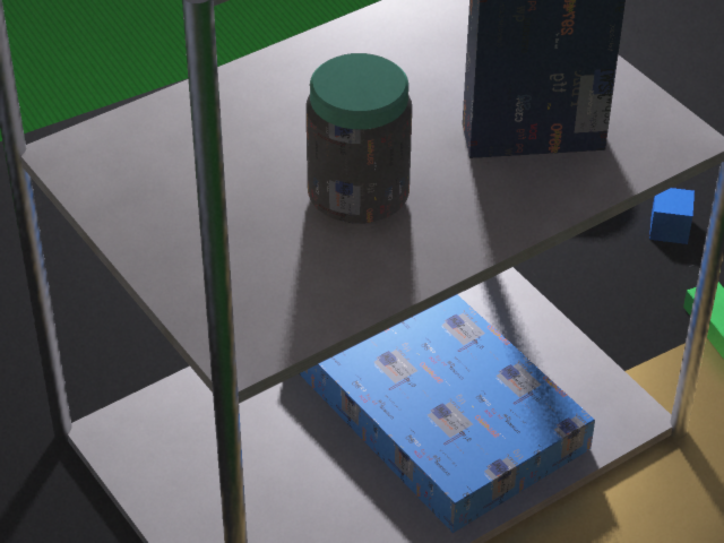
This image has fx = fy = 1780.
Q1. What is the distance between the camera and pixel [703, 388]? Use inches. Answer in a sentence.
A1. The depth of pixel [703, 388] is 58 inches.

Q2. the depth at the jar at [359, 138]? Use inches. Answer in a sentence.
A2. The depth of the jar at [359, 138] is 43.8 inches.

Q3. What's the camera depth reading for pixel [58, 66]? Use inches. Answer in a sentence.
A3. The scene depth at pixel [58, 66] is 116.7 inches.

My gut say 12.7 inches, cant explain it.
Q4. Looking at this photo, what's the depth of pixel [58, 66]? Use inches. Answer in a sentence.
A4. Pixel [58, 66] sits 116.7 inches from the camera.

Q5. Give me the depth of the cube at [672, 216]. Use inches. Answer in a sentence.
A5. The distance between the lens and the cube at [672, 216] is 62.2 inches.

